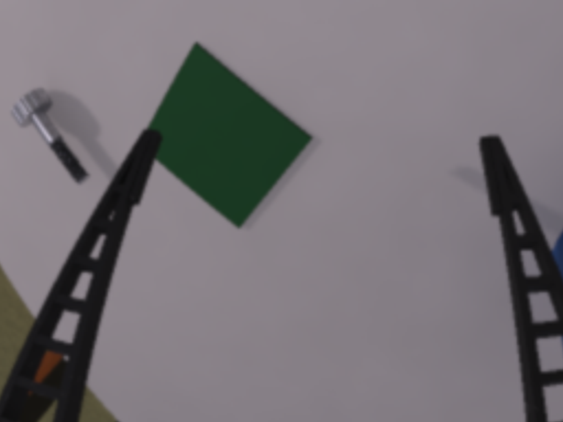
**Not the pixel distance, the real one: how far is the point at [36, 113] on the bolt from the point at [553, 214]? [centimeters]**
about 26.6 cm

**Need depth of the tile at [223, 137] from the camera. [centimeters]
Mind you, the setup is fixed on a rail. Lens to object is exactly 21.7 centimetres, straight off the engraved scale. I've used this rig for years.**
21.7 cm

